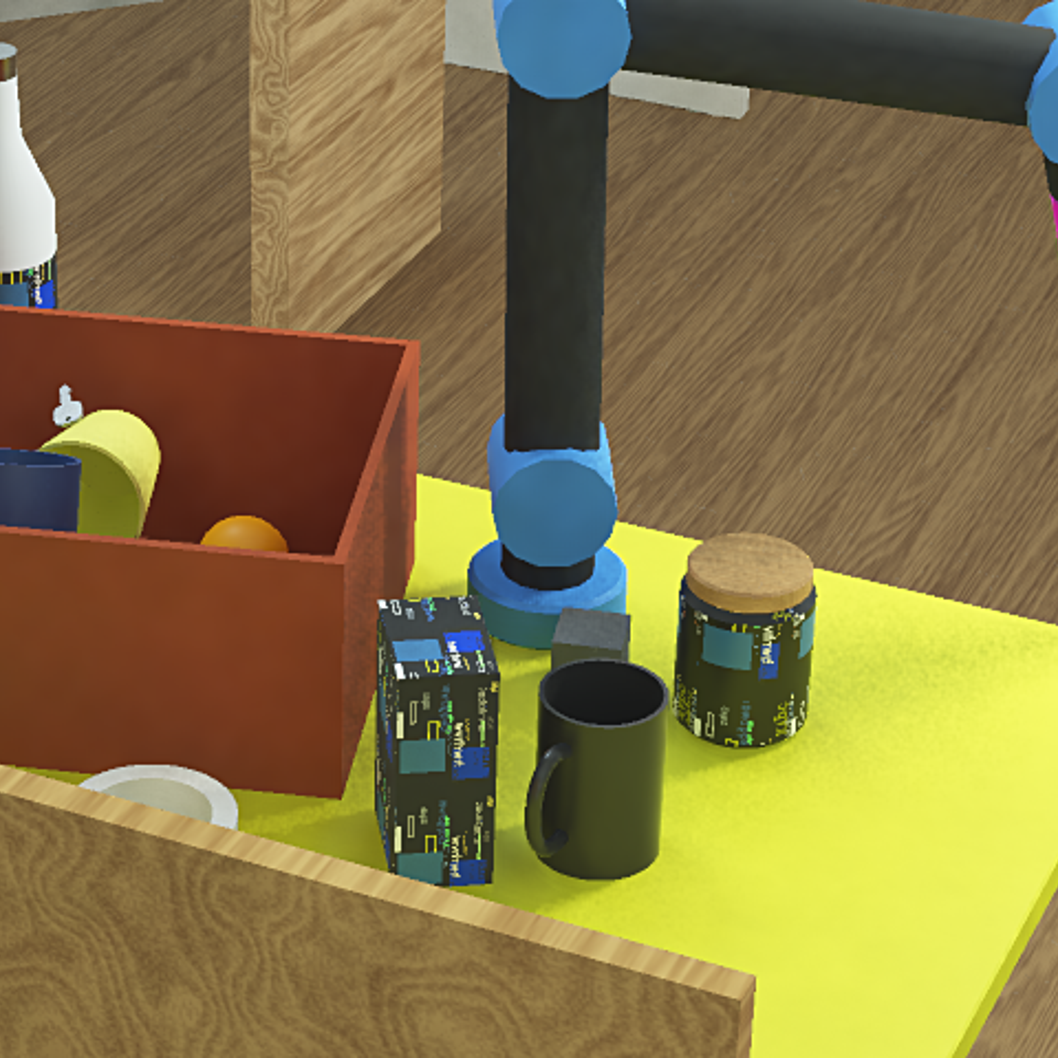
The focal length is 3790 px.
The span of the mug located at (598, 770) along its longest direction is 0.13 m.
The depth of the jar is 2.37 m.
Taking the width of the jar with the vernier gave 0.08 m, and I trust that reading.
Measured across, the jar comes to 0.08 m.
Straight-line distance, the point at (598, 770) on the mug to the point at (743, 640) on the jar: 0.16 m.
